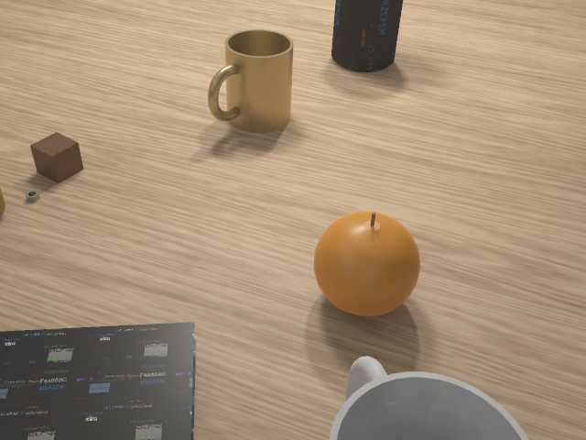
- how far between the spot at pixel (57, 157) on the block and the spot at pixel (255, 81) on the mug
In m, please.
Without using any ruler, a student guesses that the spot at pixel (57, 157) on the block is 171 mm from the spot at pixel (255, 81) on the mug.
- 0.192 metres.
